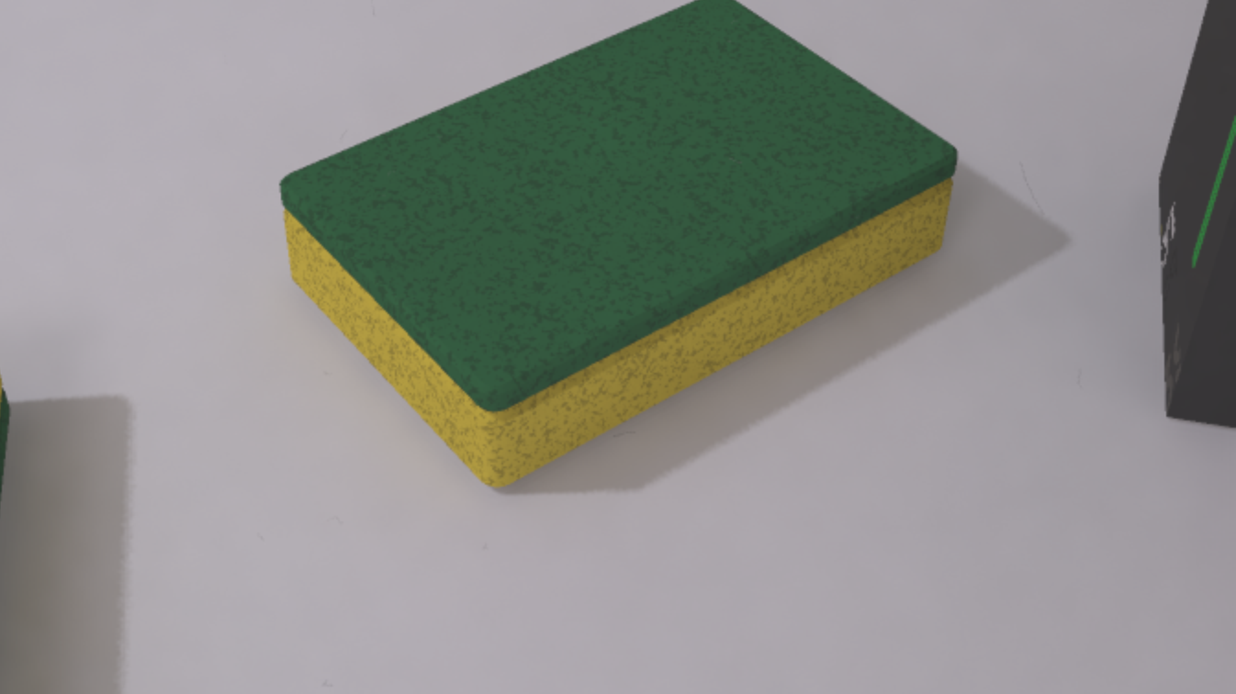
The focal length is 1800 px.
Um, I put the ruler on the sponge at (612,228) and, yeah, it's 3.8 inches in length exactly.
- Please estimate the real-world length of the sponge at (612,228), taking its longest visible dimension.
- It's 3.8 inches long.
